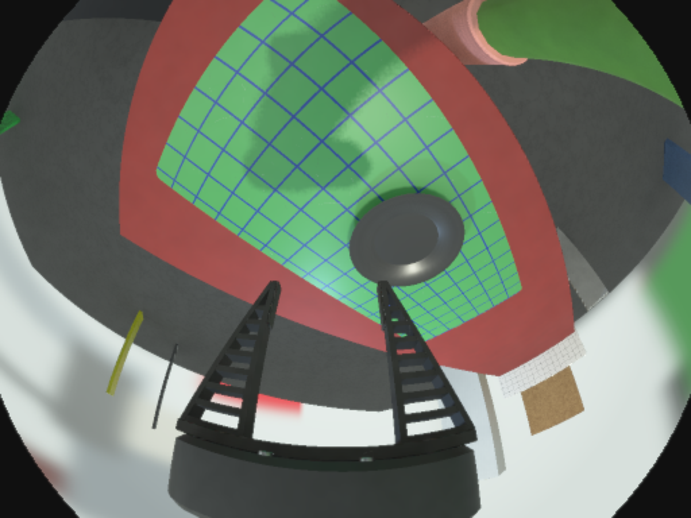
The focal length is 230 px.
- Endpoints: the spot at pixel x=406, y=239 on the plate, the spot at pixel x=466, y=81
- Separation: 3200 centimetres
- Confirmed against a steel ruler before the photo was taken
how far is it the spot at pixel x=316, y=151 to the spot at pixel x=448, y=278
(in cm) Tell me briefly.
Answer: About 30.2 centimetres.
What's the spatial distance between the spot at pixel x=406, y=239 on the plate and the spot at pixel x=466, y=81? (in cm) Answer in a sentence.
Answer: It looks closer to 22.2 centimetres, so I'd double-check that 3200 centimetres.
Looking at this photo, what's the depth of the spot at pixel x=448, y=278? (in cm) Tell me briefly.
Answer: About 38.1 centimetres from the camera.
